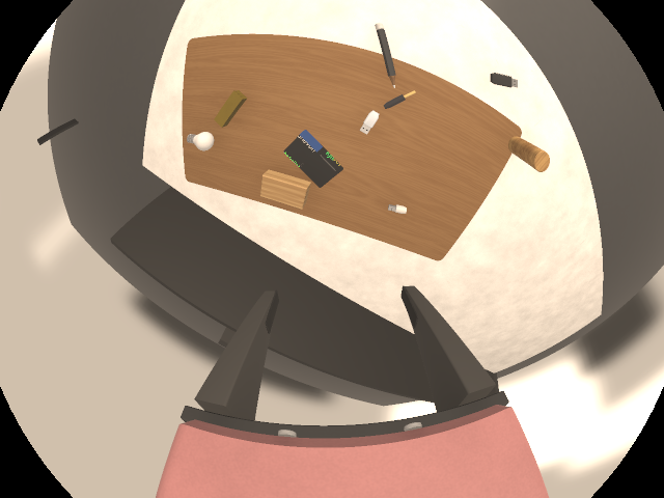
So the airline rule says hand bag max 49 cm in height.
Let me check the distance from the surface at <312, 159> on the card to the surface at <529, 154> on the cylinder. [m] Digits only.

0.316

